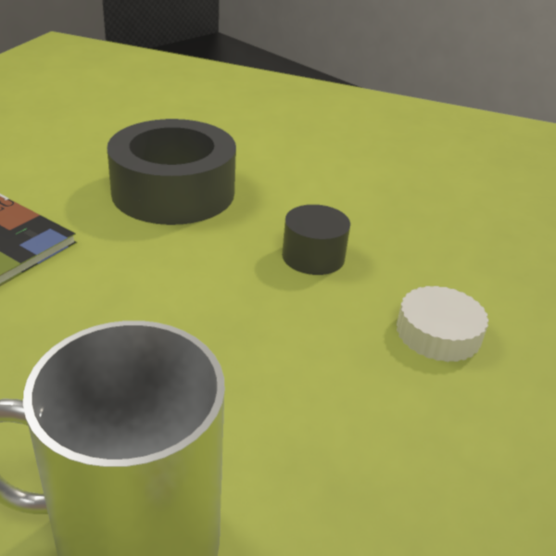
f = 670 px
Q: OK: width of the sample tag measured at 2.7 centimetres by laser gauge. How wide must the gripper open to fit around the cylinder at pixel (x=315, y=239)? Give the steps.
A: Depth: about 52.5 cm
Edges: (284, 236), (347, 242)
Apparent span = sqrt((347 - 284)^2 + (242 - 236)^2) = 63 px
Physical span = depth * apparent span / focal length = 52.5 * 63 / 670 = 4.9 cm
